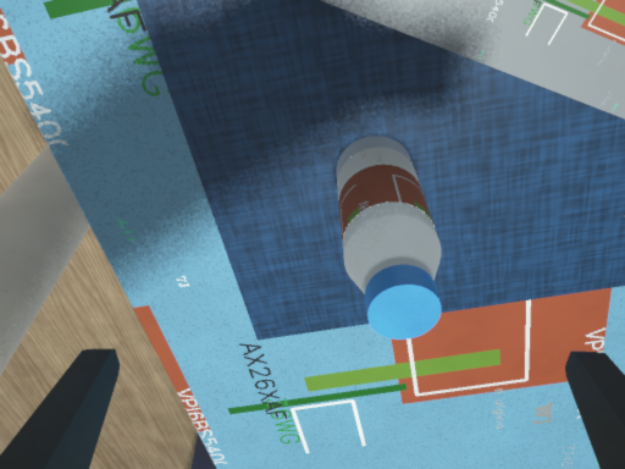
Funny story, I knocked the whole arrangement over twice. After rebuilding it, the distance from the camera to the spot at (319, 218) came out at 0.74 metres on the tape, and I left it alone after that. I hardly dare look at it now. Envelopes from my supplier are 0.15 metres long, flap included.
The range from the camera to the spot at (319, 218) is 0.74 metres.
